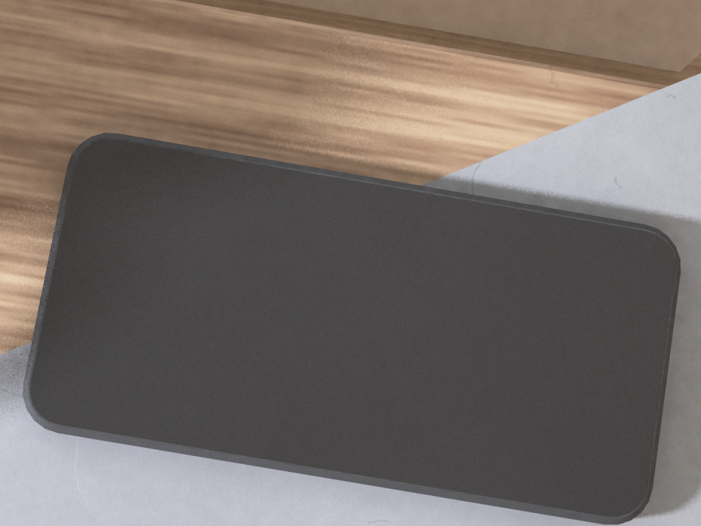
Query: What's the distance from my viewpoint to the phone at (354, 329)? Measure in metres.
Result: about 0.271 m
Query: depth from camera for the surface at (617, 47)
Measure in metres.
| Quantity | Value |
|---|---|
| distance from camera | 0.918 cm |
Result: 0.918 cm can't be right. It looks like about 0.918 m.
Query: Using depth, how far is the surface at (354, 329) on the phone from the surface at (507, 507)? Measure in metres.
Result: about 0.054 m
